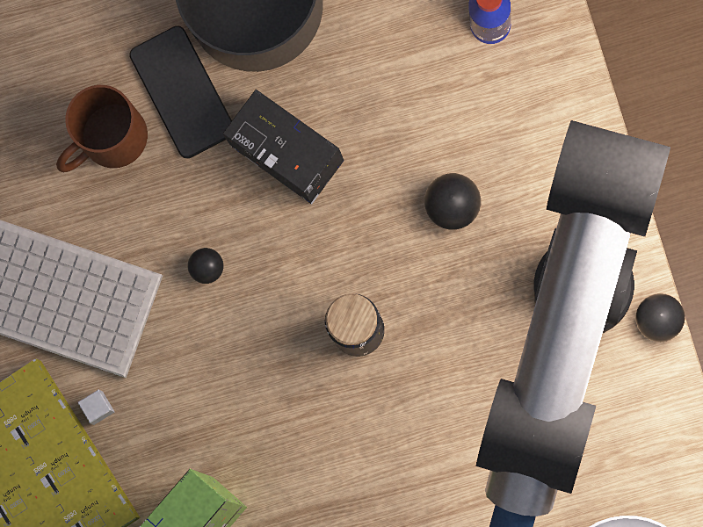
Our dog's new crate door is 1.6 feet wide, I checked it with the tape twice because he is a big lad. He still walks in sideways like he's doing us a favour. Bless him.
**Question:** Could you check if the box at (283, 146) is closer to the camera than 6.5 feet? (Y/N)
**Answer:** N

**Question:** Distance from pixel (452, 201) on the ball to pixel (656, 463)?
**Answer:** Roughly 1.3 feet

